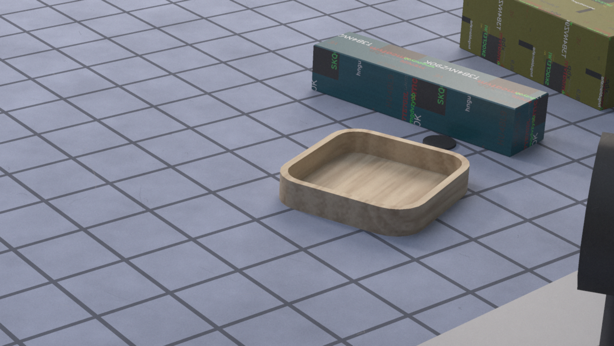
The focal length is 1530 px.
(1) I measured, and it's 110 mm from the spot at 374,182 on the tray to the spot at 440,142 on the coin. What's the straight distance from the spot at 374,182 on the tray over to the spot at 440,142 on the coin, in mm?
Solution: 110
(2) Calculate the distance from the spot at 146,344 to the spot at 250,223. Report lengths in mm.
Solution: 195
